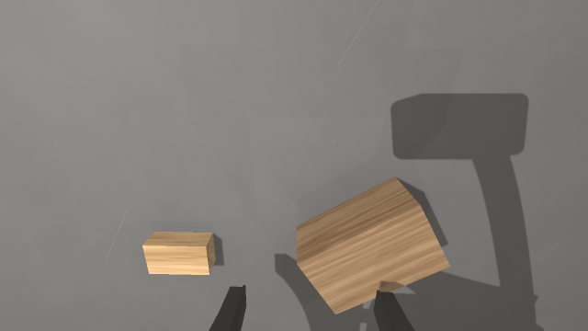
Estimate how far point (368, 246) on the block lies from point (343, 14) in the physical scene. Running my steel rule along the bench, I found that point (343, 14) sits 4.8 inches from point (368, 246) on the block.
4.8 inches
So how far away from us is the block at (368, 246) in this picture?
5.5 inches
